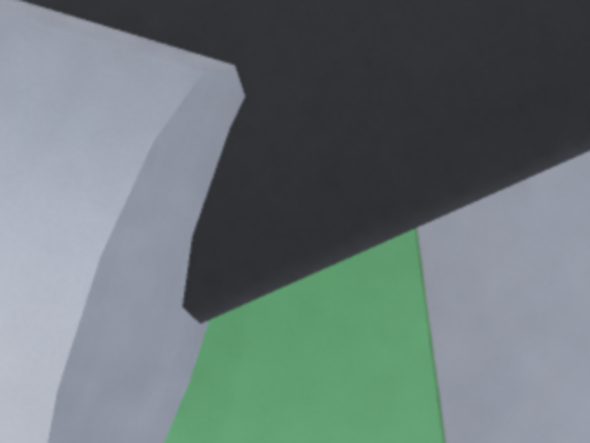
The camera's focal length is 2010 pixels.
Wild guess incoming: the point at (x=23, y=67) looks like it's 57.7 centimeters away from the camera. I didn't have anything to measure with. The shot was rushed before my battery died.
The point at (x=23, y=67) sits 33.6 centimeters from the camera.
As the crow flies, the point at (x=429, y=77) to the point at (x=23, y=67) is 10.3 centimeters.
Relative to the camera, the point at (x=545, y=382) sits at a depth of 163.1 centimeters.
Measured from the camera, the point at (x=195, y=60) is 35.6 centimeters away.
